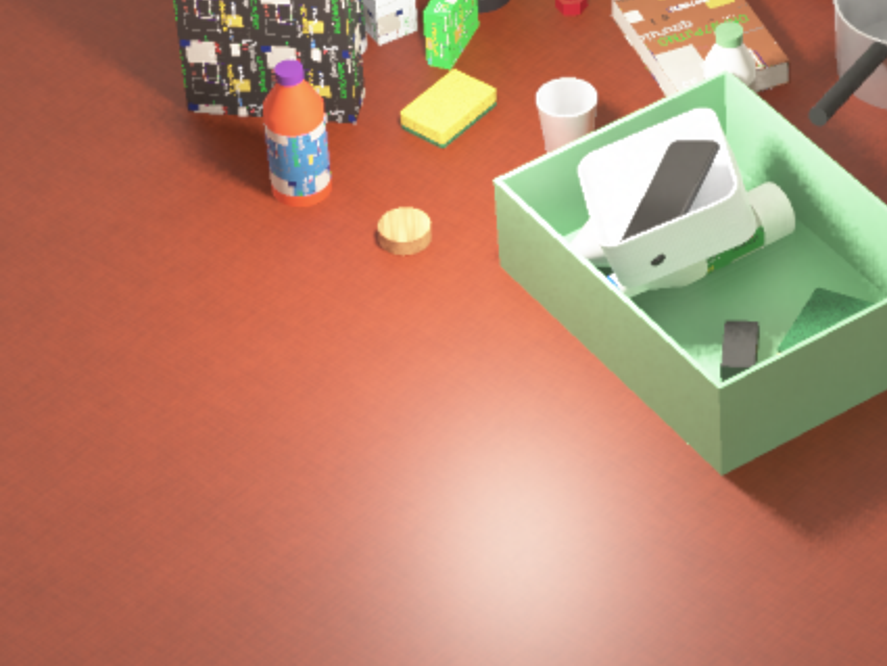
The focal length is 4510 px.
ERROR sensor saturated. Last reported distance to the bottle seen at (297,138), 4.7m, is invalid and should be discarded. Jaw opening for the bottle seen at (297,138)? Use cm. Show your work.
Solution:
Depth ~ 481.2 cm
Edges: (265, 136), (323, 129)
Size in pixels = sqrt((323 - 265)**2 + (136 - 129)**2) = 58 px
True size = depth * size in pixels / focal length = 481.2 * 58 / 4510 = 6.2 cm
